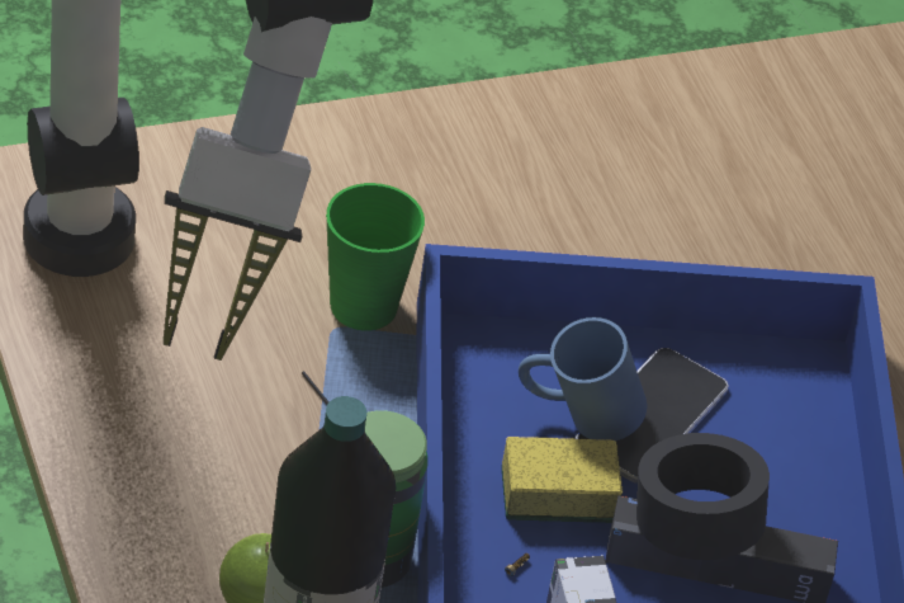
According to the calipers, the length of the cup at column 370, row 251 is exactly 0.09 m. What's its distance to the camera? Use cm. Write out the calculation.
Physical span ≈ 9.0 cm (your figure)
Opposite edges: (375, 183), (375, 329)
Span in the image = 329 - 183 = 146 px
Focal length ≈ 3190 px
Depth = focal length * physical span / span in the image = 3190 * 9.0 / 146 = 196.6 cm
